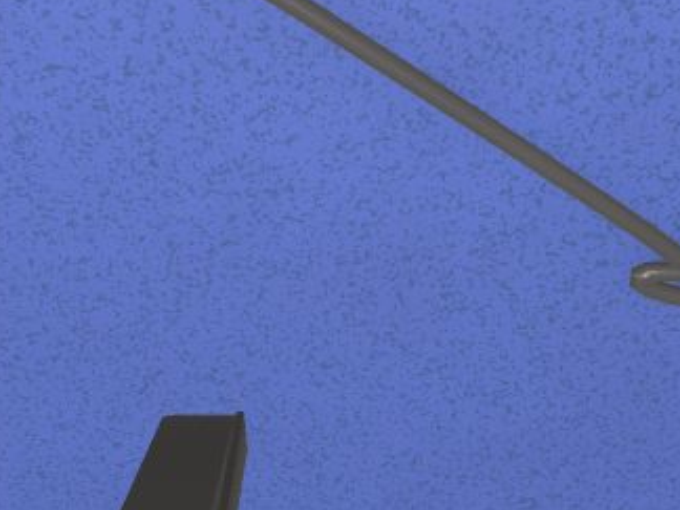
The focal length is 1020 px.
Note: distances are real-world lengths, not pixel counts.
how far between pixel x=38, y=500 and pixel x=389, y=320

15.2cm

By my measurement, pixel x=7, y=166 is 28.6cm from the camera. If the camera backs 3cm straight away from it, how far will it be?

31.6cm

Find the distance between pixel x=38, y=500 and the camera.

36.7cm

